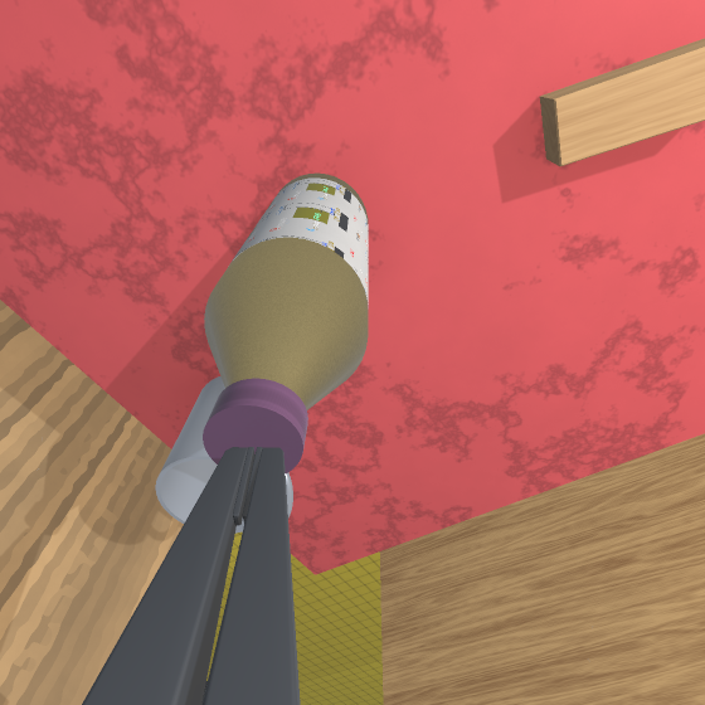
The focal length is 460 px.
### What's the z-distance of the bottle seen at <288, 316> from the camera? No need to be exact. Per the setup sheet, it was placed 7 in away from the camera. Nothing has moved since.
7 in.

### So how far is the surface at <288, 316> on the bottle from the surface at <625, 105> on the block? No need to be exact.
10 in.

